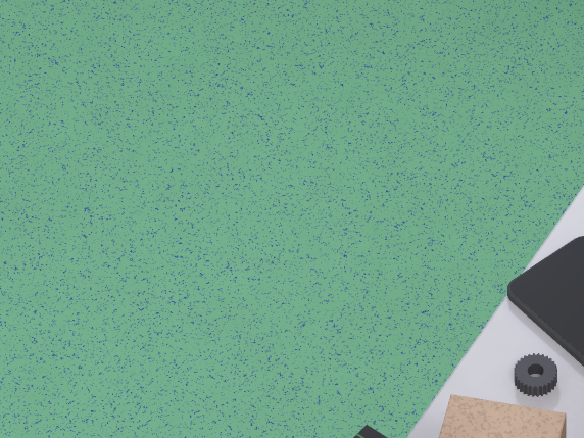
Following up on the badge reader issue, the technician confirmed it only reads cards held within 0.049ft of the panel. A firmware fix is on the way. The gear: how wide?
Maybe 0.1ft.
